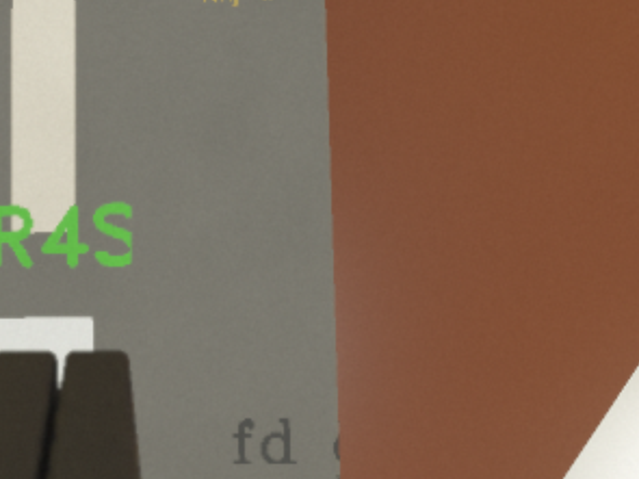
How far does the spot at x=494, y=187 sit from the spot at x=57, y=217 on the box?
121 millimetres
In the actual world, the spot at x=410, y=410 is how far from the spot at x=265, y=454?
77 millimetres
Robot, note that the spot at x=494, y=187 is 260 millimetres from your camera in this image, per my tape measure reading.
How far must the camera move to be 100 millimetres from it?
160 millimetres
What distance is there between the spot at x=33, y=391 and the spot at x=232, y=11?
108 millimetres
